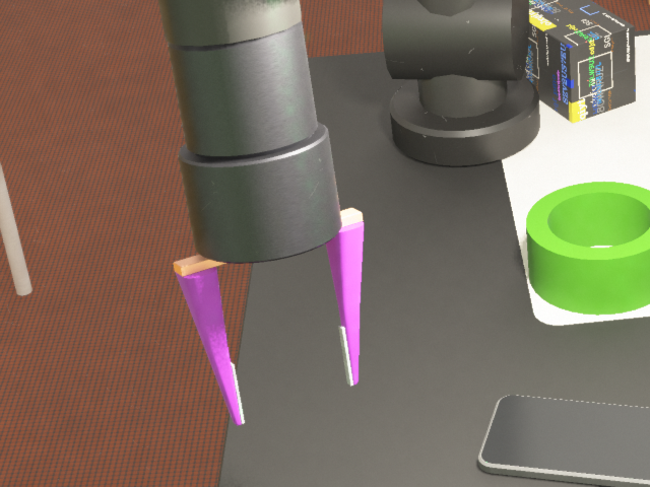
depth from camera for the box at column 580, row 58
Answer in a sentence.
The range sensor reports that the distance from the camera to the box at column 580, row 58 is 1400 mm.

The camera sees the box at column 580, row 58 at a depth of 1400 mm.

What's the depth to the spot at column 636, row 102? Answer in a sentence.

The scene depth at the spot at column 636, row 102 is 1447 mm.

